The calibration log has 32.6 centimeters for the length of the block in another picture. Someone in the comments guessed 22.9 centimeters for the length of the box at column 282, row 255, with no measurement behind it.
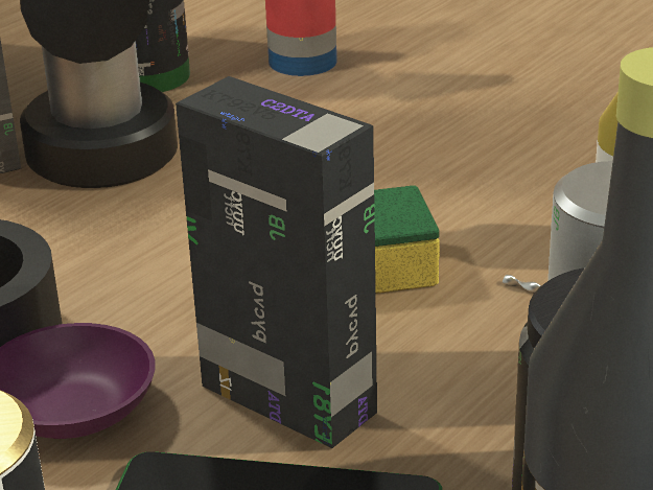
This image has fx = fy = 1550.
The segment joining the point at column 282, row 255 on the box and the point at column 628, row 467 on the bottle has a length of 28.6 centimeters.
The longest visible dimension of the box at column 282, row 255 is 17.6 centimeters.
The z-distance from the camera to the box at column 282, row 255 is 75.6 centimeters.
